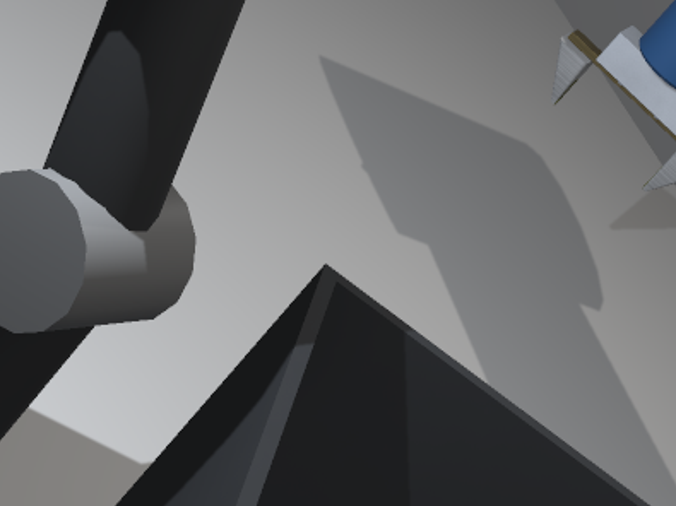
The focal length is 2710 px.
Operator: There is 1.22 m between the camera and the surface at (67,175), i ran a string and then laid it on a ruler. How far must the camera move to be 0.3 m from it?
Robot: 0.92 m
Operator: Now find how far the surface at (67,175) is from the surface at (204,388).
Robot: 0.43 m
